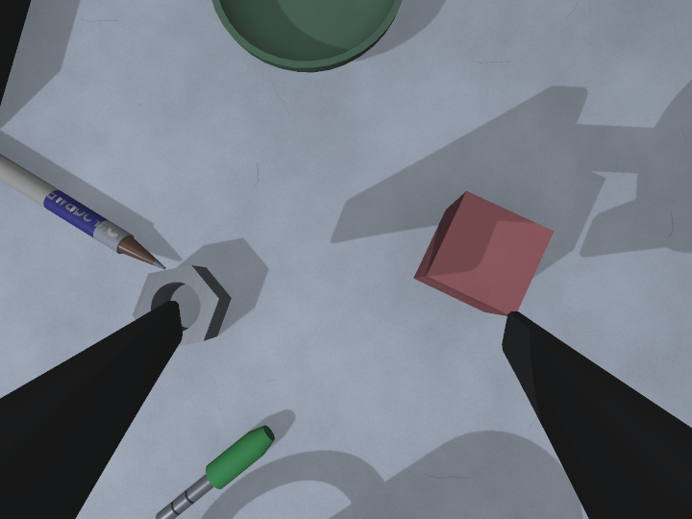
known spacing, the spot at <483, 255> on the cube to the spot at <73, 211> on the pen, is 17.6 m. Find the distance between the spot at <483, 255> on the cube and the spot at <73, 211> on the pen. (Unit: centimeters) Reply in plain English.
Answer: That 17.6 m doesn't fit this picture. I'd estimate 17.6 centimeters.
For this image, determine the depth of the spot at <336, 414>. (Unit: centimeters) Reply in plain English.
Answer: 17.9 centimeters, roughly.
